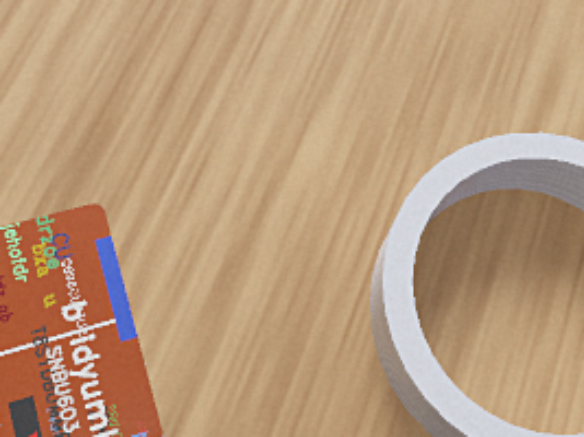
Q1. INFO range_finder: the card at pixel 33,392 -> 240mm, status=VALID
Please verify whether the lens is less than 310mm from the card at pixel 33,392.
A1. yep

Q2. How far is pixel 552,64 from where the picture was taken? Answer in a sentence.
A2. Pixel 552,64 has a depth from the camera of 285mm.

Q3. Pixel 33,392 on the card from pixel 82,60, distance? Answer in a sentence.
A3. A string stretched from pixel 33,392 on the card to pixel 82,60 would measure 100mm.

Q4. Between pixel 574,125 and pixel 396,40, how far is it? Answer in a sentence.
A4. The segment joining pixel 396,40 and pixel 574,125 has a length of 65mm.

